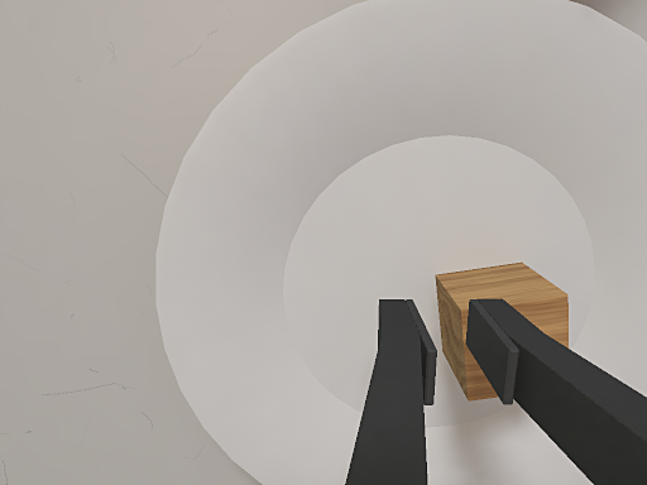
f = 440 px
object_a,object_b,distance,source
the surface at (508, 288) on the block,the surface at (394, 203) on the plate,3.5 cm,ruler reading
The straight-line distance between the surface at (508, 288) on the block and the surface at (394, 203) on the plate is 3.5 cm.
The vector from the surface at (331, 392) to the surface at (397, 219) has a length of 5.5 cm.
